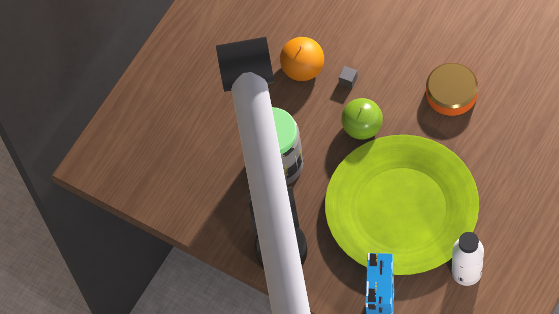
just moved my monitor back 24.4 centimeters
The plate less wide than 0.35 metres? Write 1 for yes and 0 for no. 1
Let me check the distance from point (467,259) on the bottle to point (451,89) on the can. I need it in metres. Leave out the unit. 0.33
